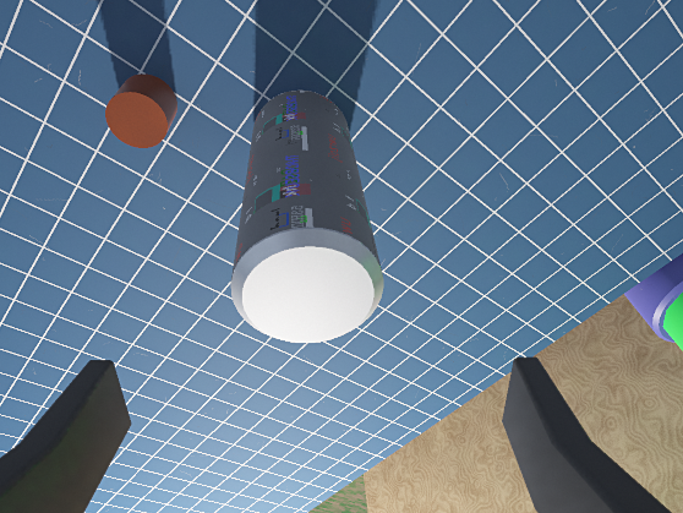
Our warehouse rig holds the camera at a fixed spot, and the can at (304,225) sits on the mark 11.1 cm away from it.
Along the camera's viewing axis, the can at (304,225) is 11.1 cm out.
